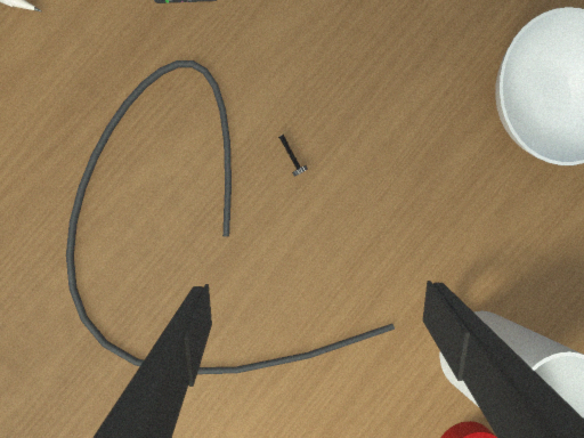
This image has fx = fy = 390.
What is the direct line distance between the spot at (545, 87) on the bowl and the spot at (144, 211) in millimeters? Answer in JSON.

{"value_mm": 400}

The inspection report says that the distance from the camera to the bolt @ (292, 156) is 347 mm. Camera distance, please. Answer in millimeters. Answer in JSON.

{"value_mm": 347}

